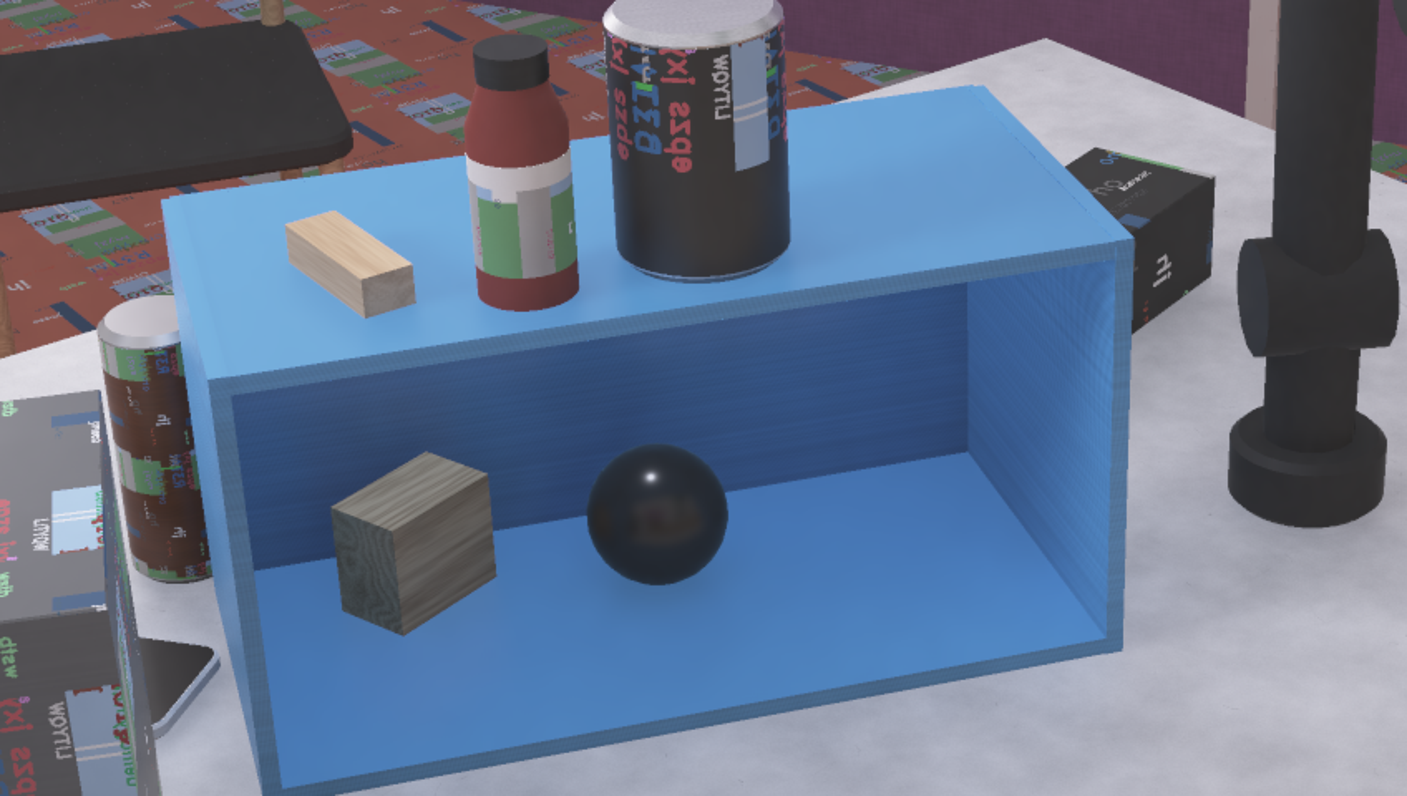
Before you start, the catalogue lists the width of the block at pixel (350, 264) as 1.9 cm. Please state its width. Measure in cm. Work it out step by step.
True size = 1.9 cm (given)
So the width is 1.9 cm.
